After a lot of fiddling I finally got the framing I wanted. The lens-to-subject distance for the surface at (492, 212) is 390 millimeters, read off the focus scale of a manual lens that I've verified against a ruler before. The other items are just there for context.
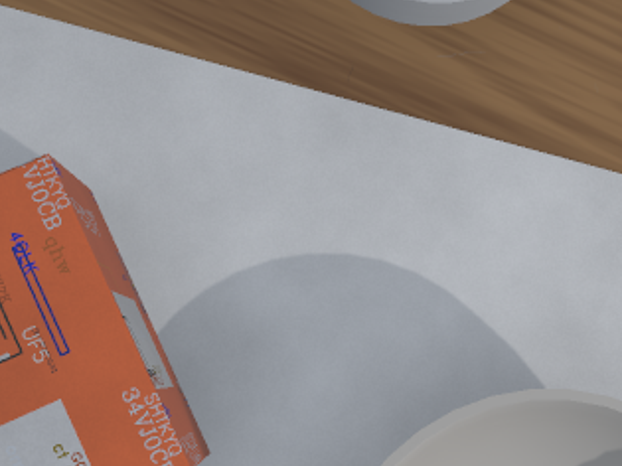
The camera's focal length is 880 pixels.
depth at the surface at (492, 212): 390 millimeters
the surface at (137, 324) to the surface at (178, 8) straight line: 148 millimeters
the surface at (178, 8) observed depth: 405 millimeters
